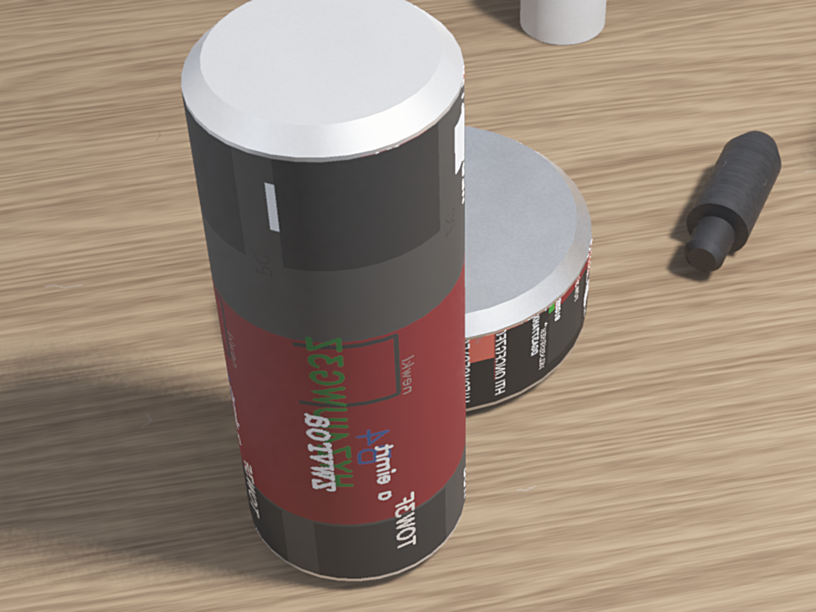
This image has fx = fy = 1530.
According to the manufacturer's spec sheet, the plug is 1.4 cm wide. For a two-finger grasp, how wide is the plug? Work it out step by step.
True size ≈ 1.4 cm (given)
So the width is 1.4 cm.
